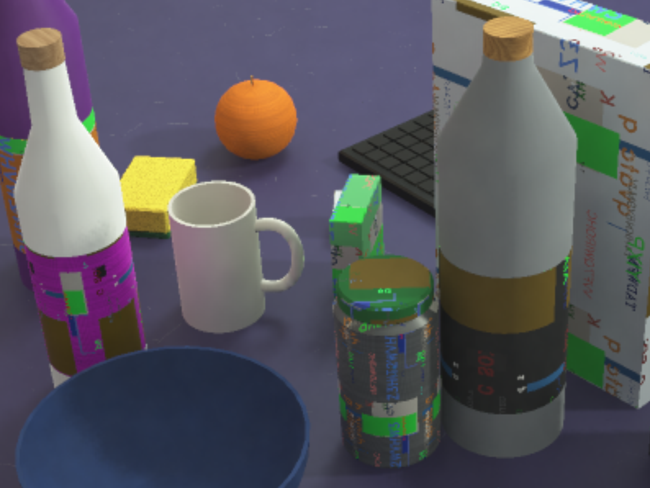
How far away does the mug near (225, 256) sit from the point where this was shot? 112.9 cm
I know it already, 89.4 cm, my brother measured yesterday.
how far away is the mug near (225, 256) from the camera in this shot 89.4 cm
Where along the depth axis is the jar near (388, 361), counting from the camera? 76.1 cm
